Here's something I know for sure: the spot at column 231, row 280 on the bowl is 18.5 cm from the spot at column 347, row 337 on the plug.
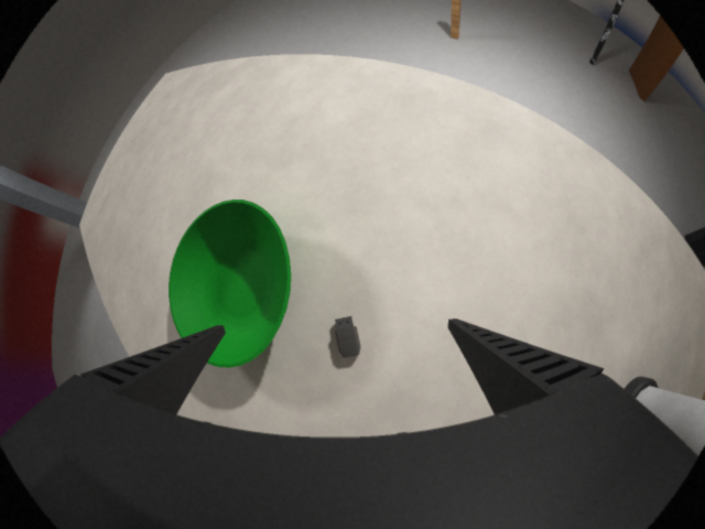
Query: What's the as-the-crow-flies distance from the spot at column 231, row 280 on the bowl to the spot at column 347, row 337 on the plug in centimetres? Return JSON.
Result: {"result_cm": 18.5}
